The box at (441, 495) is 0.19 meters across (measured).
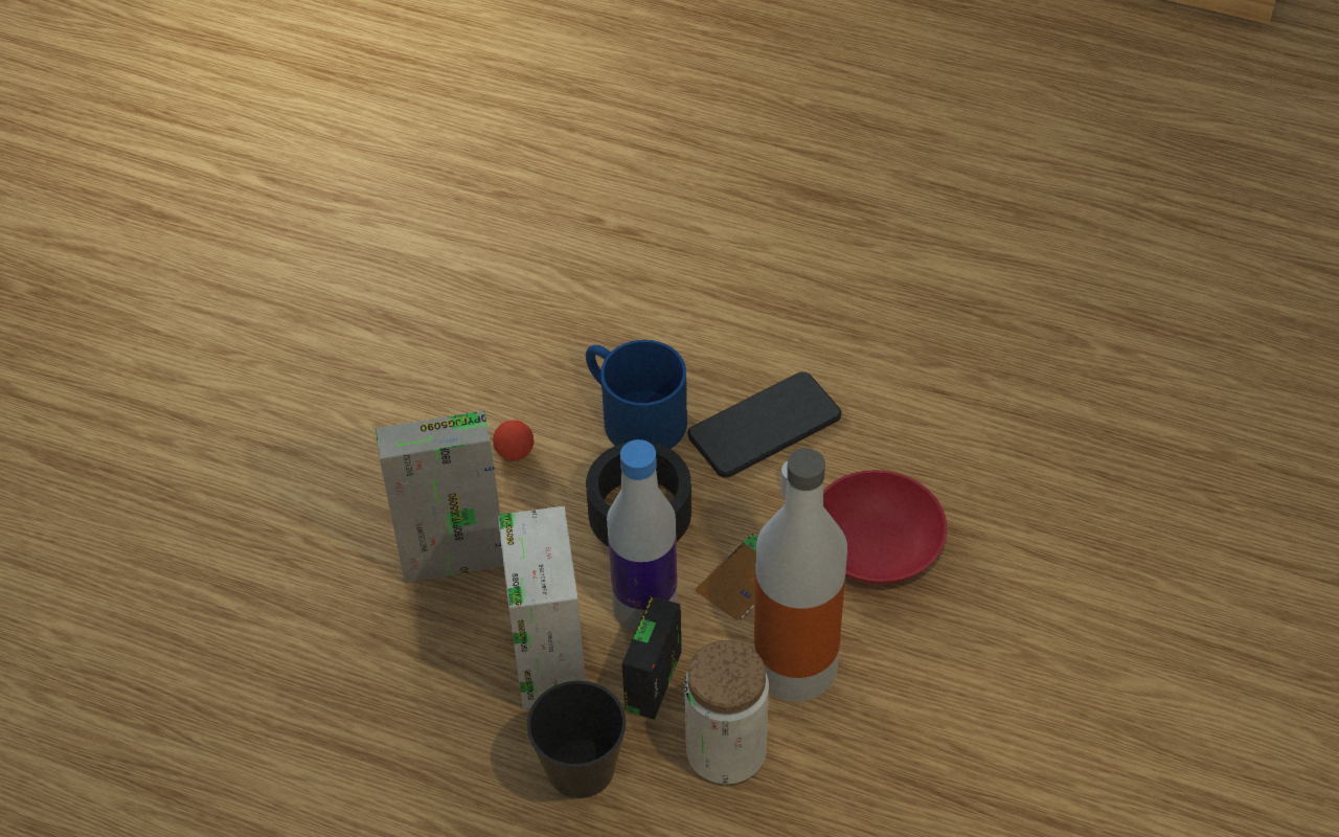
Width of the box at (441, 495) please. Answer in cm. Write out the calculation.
Real size = 19.0 cm (given)
There's nothing to calculate: the width is 19.0 cm.
